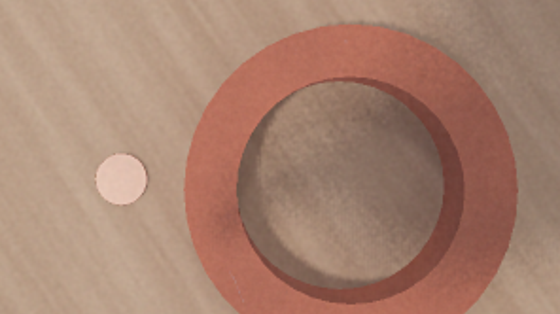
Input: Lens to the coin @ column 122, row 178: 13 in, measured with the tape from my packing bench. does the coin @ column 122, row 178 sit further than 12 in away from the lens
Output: yes
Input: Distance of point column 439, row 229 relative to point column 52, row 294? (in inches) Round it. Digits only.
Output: 7
